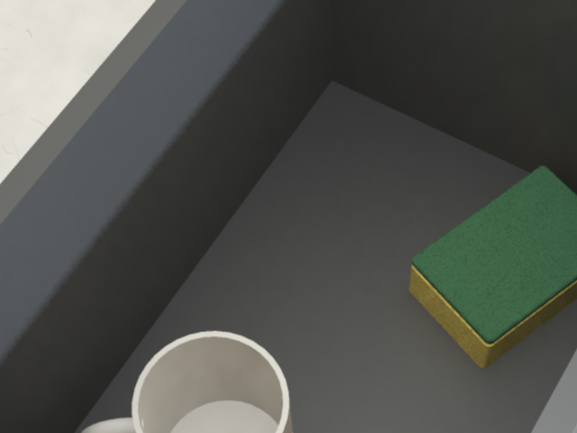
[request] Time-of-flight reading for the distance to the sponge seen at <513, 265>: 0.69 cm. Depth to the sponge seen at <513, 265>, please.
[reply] That 0.69 cm doesn't fit this picture. I'd estimate 0.686 meters.
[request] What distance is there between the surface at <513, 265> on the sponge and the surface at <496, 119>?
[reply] Roughly 0.103 meters
